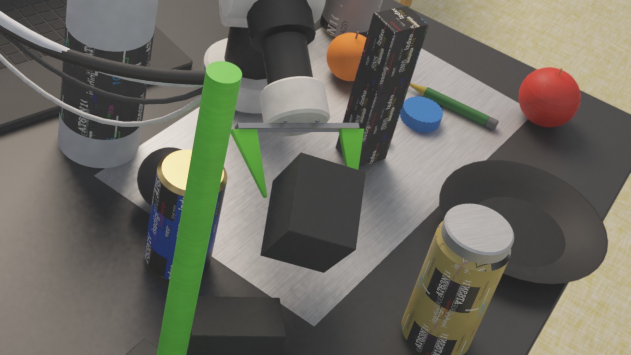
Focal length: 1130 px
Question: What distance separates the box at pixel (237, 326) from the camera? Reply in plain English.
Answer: I'd say 1.026 meters.

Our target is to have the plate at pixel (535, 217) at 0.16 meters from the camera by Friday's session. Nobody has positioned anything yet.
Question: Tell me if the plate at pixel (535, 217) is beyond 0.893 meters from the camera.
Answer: Yes.

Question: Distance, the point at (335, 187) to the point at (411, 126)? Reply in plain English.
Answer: Estimated: 0.339 meters.

